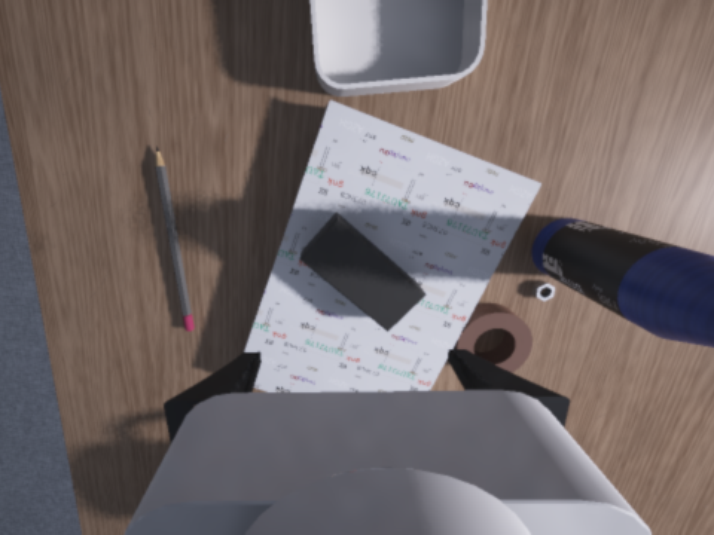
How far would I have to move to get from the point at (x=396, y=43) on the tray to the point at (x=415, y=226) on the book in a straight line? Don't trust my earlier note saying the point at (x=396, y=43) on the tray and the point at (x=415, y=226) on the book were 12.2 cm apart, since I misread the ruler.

Somewhere around 11.8 cm.

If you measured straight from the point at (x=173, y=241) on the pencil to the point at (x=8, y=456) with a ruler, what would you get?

146.6 cm or so.

